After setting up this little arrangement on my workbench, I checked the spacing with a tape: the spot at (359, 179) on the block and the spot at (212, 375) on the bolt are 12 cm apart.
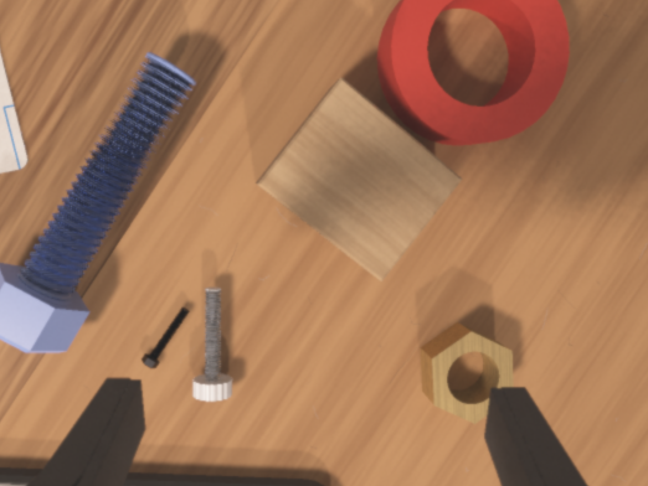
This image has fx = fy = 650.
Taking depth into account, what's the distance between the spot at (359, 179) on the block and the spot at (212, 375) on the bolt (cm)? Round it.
12
